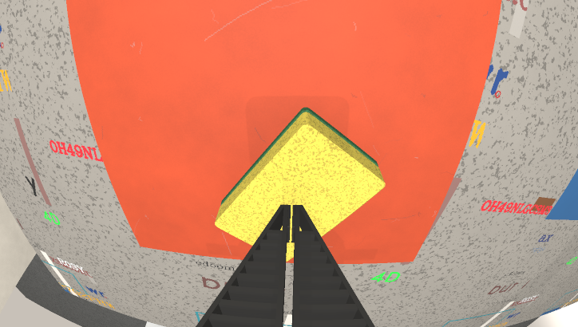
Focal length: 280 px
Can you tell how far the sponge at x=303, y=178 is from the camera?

153 mm

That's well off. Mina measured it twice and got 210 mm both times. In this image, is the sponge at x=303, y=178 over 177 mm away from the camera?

yep

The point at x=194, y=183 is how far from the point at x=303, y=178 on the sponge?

117 mm

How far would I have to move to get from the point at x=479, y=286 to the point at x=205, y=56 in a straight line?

536 mm

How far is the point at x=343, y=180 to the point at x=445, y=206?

148 mm

